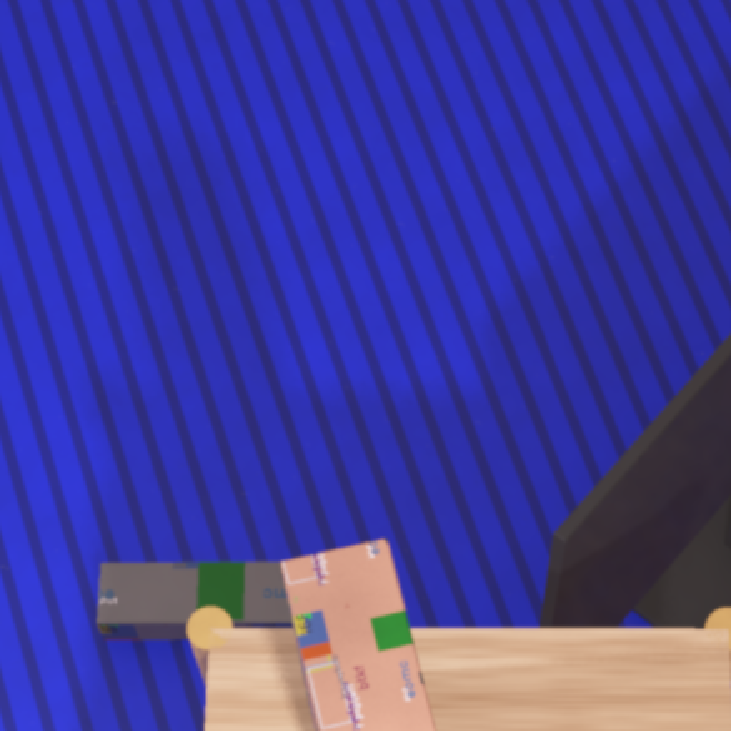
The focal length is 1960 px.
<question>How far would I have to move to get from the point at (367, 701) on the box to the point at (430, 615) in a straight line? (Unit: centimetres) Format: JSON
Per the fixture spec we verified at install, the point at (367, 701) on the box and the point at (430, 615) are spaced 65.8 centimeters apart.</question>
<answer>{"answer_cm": 65.8}</answer>
